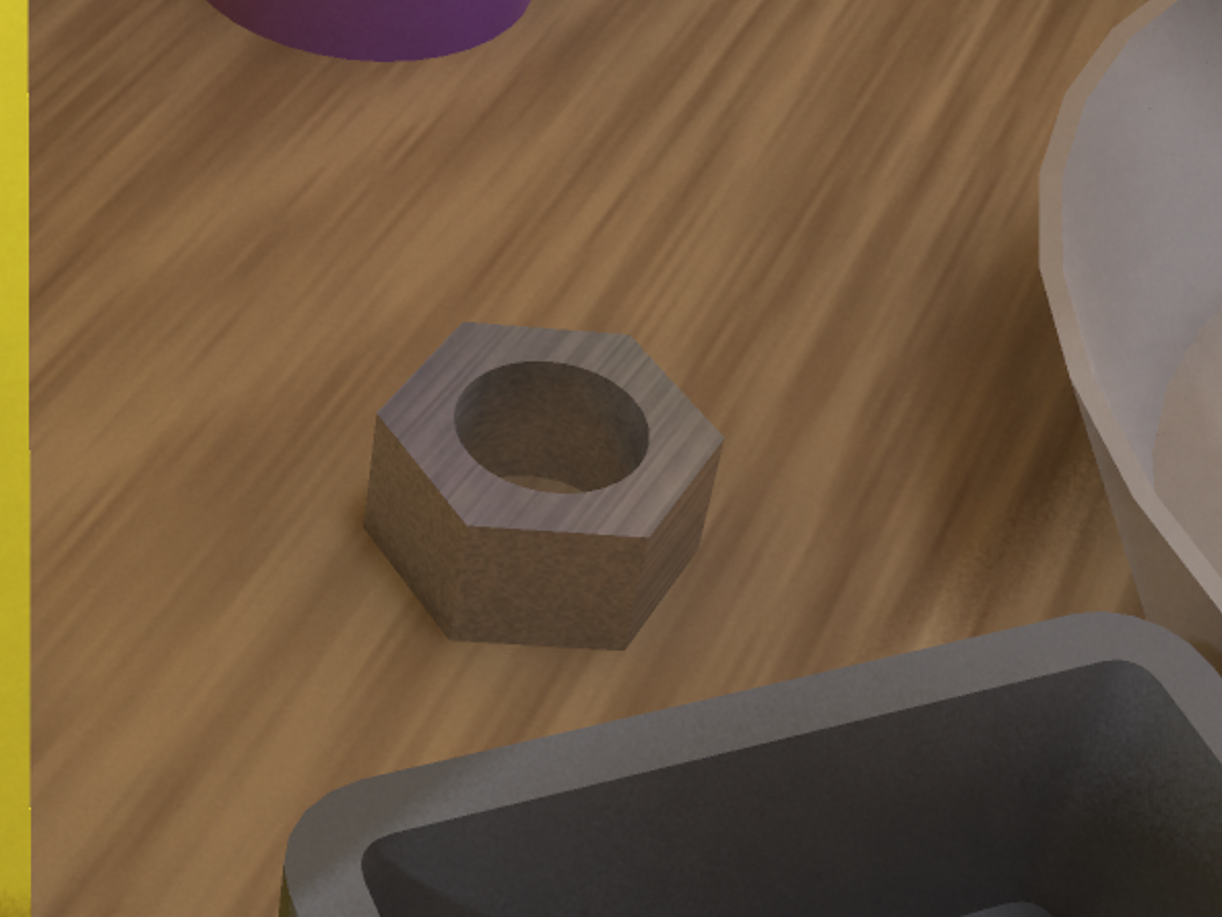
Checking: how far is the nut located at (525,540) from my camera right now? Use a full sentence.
Relative to the camera, the nut located at (525,540) sits at a depth of 12.3 inches.
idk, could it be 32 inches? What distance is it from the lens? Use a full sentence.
The nut located at (525,540) has a depth from the camera of 12.3 inches.
